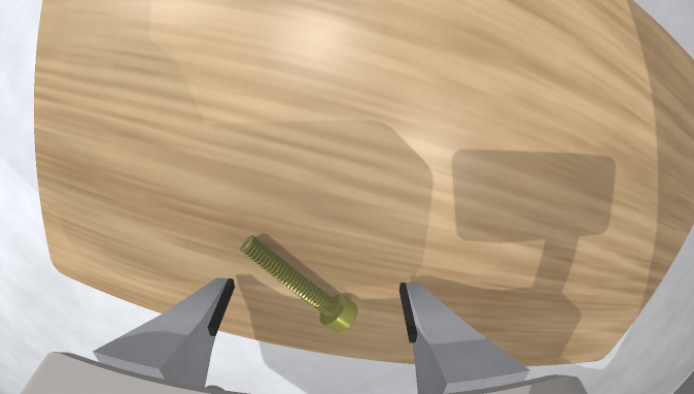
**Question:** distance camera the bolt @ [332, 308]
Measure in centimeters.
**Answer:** ~13.3 centimetres.

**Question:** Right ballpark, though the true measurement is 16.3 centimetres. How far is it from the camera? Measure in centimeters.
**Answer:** 16.3 centimetres.

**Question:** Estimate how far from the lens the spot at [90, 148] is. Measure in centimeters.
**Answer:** ~13.5 centimetres.

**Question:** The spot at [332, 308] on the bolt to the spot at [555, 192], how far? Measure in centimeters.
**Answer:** ~12.9 centimetres.

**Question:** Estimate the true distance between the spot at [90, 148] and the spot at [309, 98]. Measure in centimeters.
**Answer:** ~11.3 centimetres.

